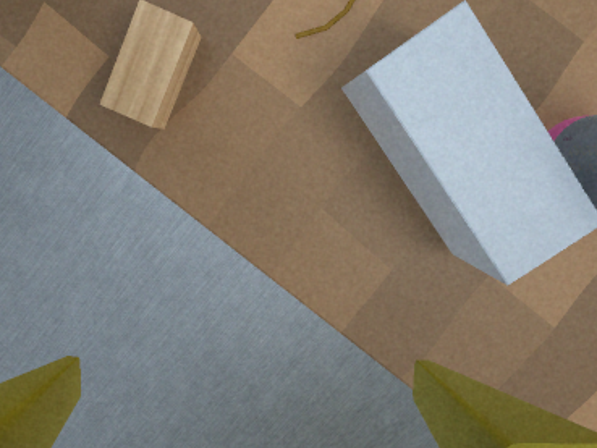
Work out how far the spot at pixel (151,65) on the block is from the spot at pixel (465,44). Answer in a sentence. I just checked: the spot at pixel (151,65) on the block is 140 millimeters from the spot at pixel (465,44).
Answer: As the crow flies, the spot at pixel (151,65) on the block to the spot at pixel (465,44) is 140 millimeters.
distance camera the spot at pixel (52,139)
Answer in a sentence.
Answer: The camera depth at the spot at pixel (52,139) is 832 millimeters.
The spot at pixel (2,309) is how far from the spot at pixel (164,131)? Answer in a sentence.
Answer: As the crow flies, the spot at pixel (164,131) to the spot at pixel (2,309) is 835 millimeters.
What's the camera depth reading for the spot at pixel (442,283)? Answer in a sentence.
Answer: Measured from the camera, the spot at pixel (442,283) is 279 millimeters away.
